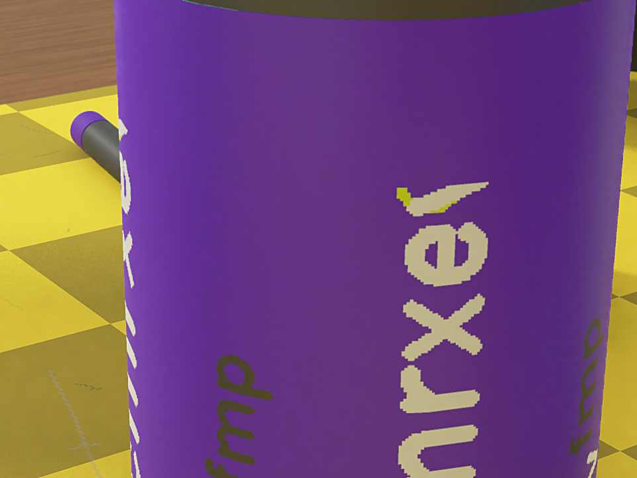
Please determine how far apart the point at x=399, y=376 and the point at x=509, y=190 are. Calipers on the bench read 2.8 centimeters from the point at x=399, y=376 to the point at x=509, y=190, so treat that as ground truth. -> 2.8 centimeters, going by the figure you gave.
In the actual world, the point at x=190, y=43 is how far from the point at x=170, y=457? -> It comes to 6.2 centimeters.
